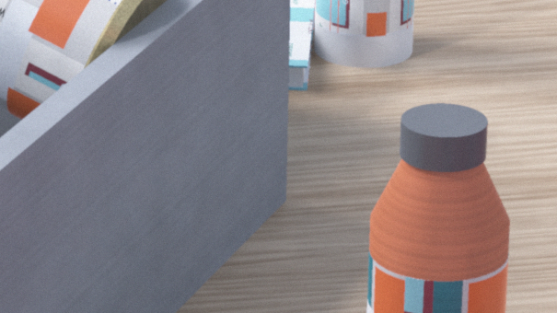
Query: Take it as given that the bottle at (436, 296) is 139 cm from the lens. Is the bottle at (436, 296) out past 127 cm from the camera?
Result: Yes
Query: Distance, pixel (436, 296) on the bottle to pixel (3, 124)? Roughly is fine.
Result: 36 cm
